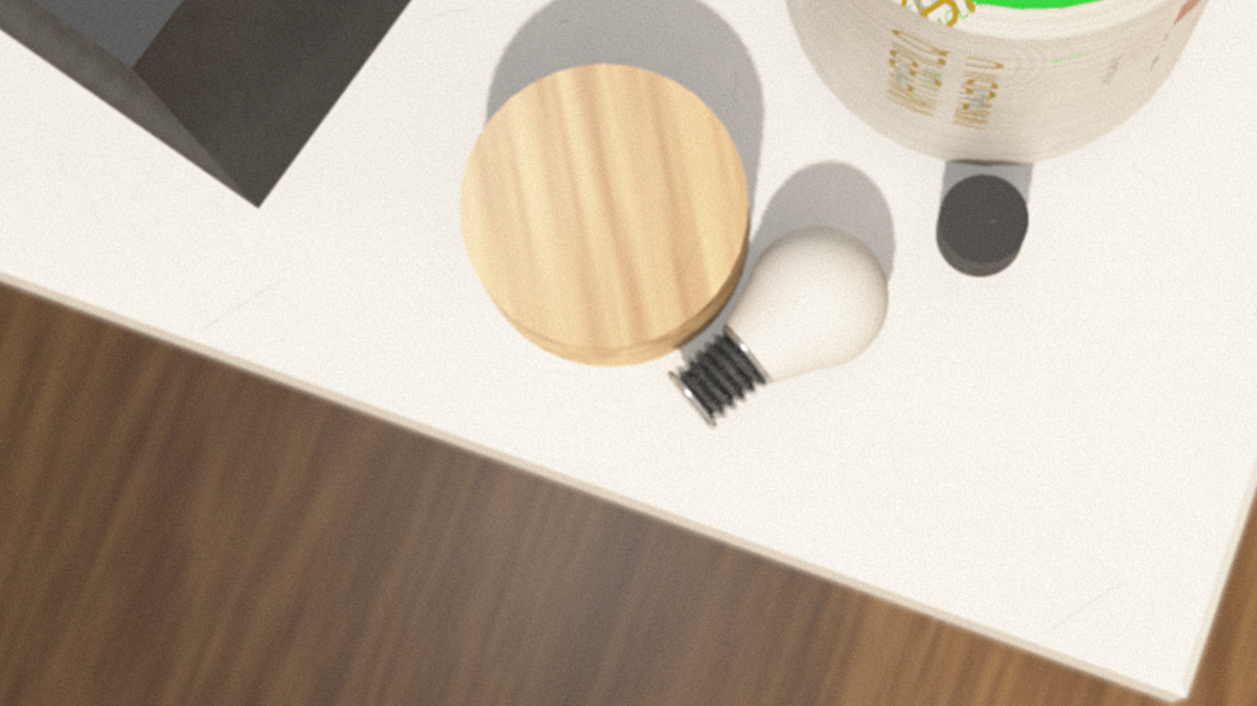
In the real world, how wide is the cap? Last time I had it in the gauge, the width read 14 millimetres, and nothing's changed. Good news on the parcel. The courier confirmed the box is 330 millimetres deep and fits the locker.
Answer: 14 millimetres
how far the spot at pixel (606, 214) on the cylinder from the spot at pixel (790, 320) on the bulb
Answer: 33 millimetres
